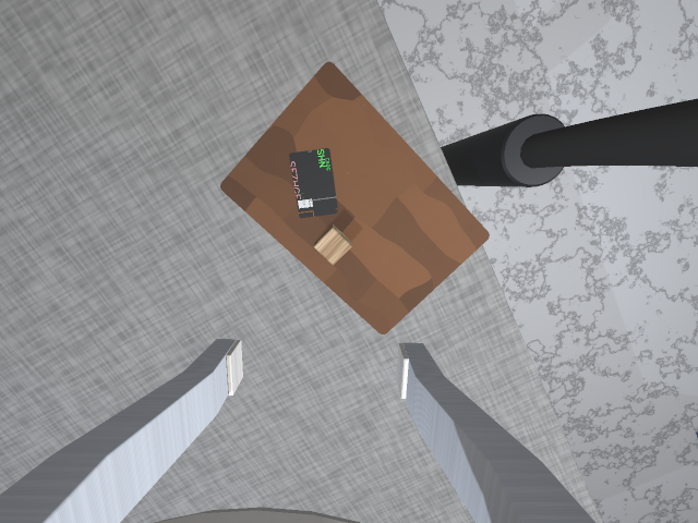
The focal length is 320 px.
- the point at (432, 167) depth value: 43 cm.
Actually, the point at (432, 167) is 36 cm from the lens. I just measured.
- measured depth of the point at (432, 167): 36 cm.
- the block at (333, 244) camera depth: 34.7 cm.
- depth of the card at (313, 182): 36 cm.
